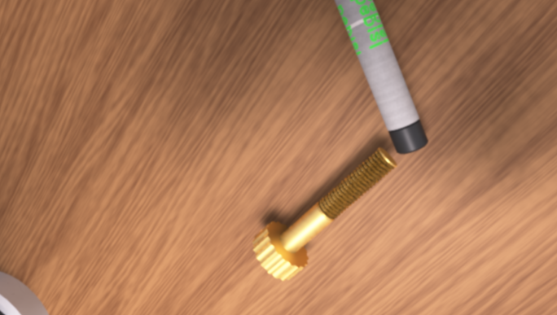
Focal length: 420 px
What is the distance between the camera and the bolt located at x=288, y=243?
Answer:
Approx. 20.9 centimeters
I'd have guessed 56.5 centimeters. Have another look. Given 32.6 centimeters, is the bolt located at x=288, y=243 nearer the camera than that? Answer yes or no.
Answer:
Yes
